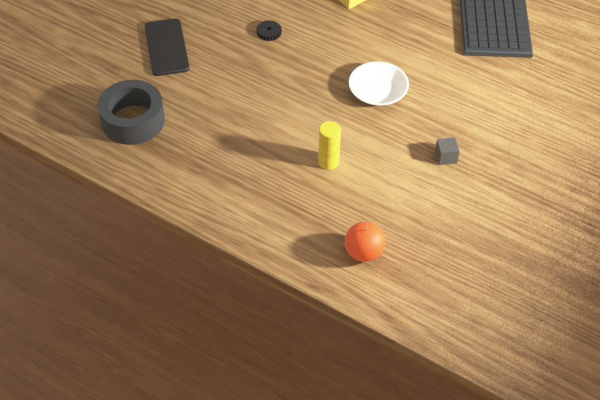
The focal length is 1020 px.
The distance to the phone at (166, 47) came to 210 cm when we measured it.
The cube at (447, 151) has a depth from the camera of 190 cm.
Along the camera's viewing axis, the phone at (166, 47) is 210 cm out.
